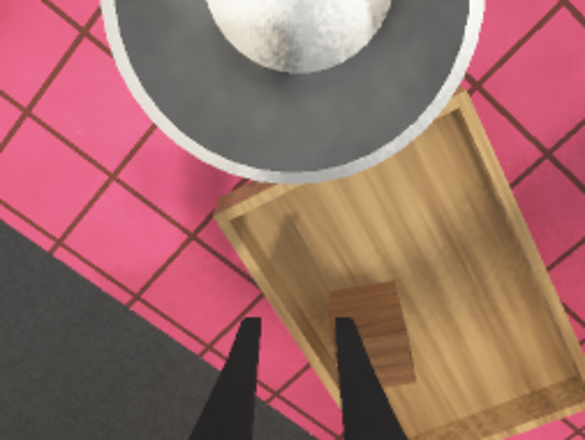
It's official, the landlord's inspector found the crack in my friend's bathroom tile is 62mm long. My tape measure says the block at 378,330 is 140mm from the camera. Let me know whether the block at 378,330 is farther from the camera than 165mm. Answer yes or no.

no

